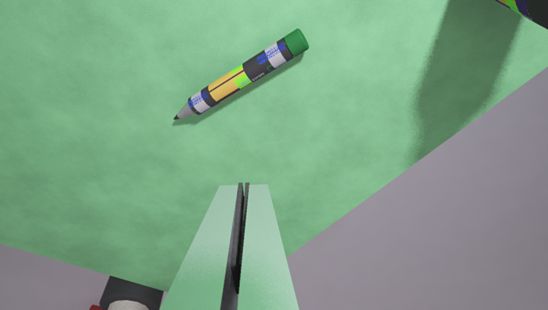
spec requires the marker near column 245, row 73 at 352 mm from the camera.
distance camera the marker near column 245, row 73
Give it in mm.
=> 252 mm
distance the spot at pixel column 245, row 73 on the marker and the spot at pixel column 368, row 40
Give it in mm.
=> 99 mm
